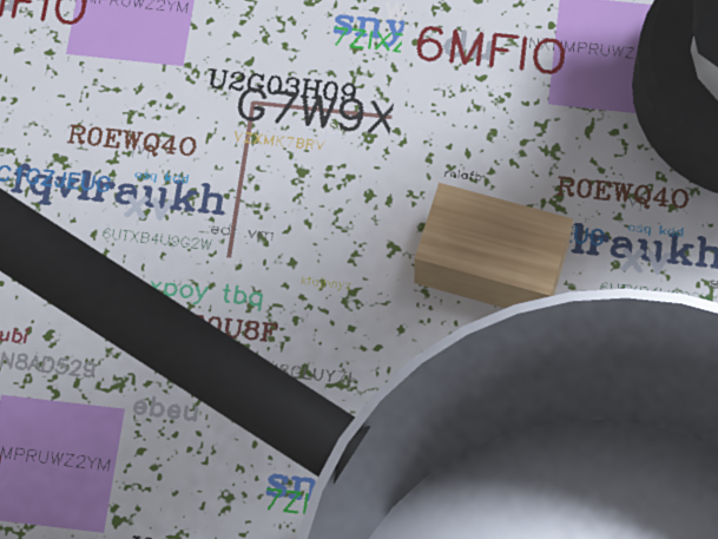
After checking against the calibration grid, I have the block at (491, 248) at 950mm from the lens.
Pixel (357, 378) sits 960mm from the camera.
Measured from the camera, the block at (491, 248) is 950mm away.
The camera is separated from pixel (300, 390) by 819mm.
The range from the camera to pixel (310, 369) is 962mm.
